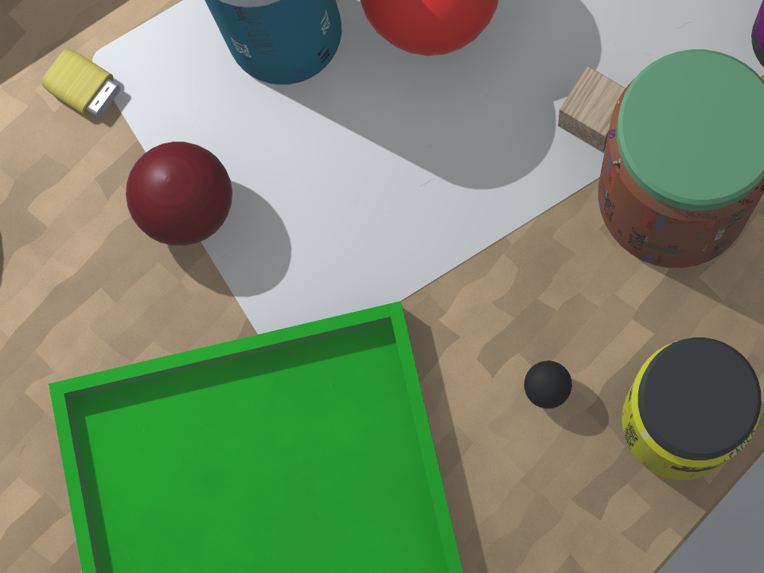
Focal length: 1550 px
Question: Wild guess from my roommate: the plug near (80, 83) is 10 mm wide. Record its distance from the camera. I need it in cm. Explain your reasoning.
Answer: Real size ≈ 2.7 cm
Edges: (68, 104), (94, 63)
Size in pixels = √((94 − 68)² + (104 − 63)²) = 49 px
Depth = focal length × real size ÷ size in pixels = 1550 × 2.7 ÷ 49 = 85.4 cm
